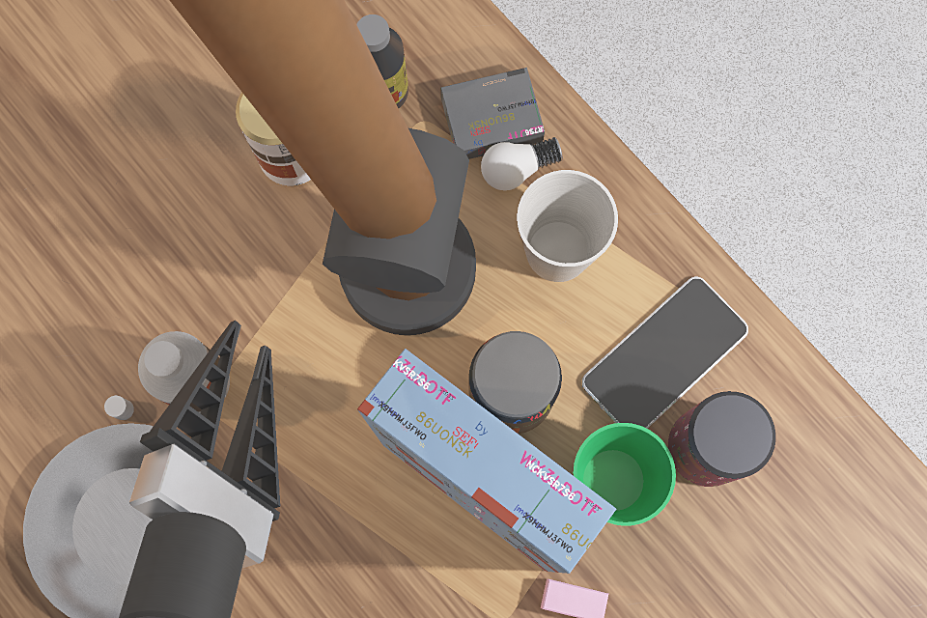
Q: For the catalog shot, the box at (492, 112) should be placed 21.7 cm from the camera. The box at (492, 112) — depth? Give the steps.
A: True span ≈ 8.8 cm
Edge pixels: (448, 124), (536, 103)
Apparent span = √((536 − 448)² + (124 − 103)²) = 90 px
Focal length ≈ 1160 px
Distance from the camera = focal length × true span / apparent span = 1160 × 8.8 / 90 = 113.4 cm
